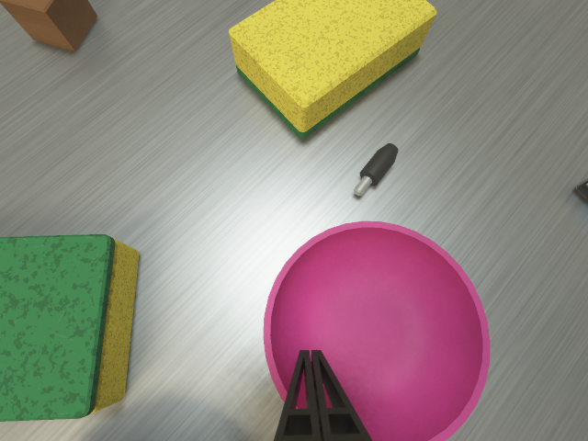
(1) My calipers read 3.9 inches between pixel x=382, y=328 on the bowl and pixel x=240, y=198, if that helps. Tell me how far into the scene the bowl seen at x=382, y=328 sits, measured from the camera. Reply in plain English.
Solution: Depth: 6.5 inches.
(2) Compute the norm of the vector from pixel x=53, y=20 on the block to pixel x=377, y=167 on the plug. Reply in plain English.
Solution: It comes to 7.9 inches.
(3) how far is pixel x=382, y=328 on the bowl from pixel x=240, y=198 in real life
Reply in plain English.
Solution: That's given as 3.9 inches.
